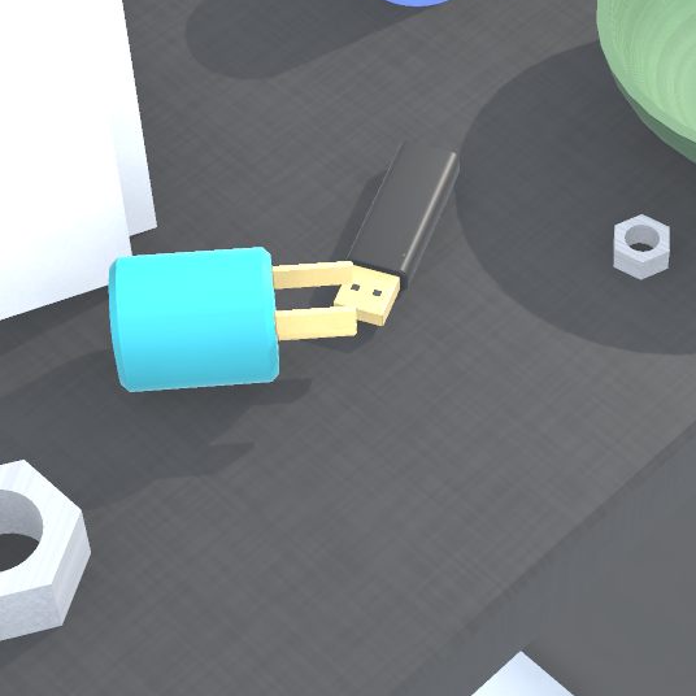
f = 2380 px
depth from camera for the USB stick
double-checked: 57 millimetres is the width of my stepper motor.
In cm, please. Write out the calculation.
Real size: about 1.6 cm
Edges: (366, 218), (425, 245)
Size in the image = sqrt((425 - 366)^2 + (245 - 218)^2) = 65 px
Depth = focal length * real size / size in the image = 2380 * 1.6 / 65 = 58.6 cm
